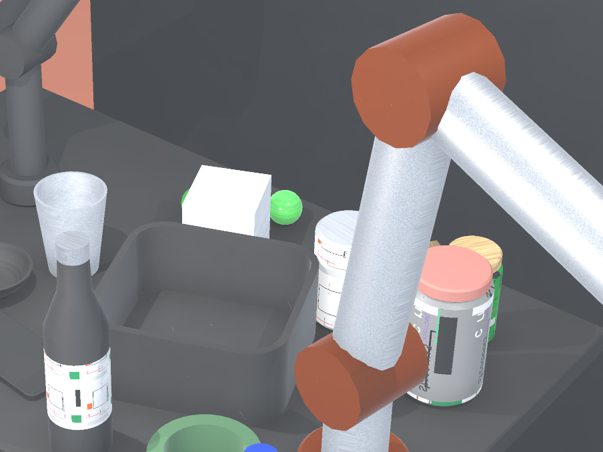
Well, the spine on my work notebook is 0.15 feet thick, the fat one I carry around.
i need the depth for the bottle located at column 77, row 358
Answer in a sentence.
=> In camera coordinates, the bottle located at column 77, row 358 has a depth of 4.9 feet.
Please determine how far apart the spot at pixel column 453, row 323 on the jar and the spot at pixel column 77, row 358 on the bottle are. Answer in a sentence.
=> The straight-line distance between the spot at pixel column 453, row 323 on the jar and the spot at pixel column 77, row 358 on the bottle is 1.2 feet.
